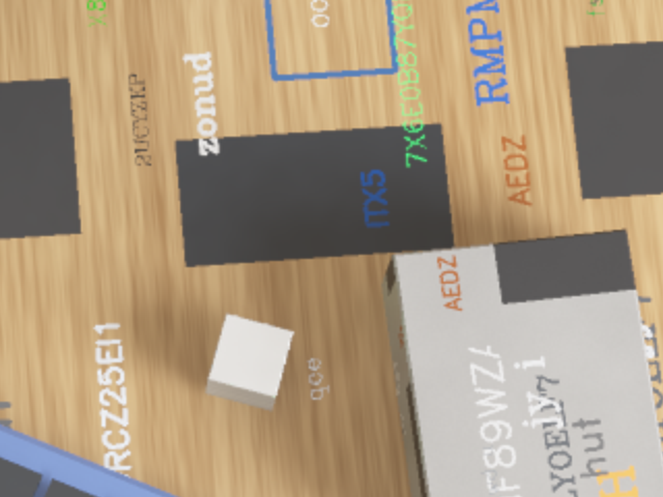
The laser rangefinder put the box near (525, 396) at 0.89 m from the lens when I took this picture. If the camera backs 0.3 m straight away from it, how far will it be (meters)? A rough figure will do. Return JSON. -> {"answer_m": 1.19}
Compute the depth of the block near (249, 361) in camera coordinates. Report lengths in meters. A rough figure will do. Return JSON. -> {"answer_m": 0.9}
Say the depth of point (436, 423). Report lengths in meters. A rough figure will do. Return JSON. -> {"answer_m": 0.89}
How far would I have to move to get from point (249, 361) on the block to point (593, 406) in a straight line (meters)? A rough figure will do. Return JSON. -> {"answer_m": 0.1}
